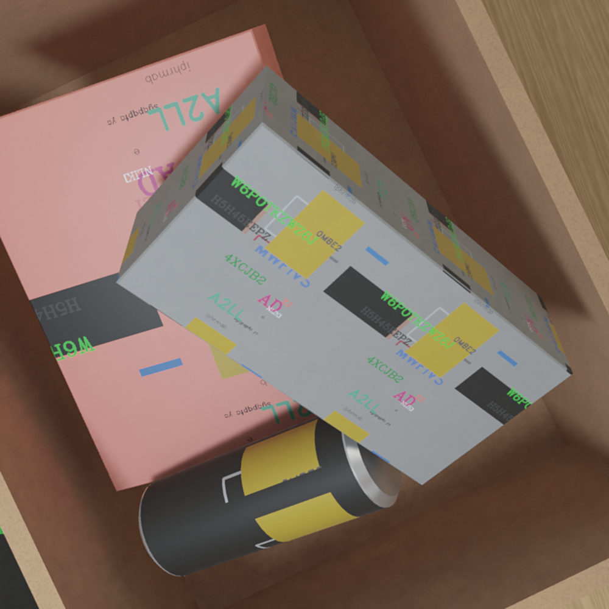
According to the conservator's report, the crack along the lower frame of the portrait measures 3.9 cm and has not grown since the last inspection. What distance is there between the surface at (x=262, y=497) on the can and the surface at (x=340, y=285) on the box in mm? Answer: approx 128mm
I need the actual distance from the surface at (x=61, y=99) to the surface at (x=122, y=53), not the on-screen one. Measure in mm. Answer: Looks like 211mm.
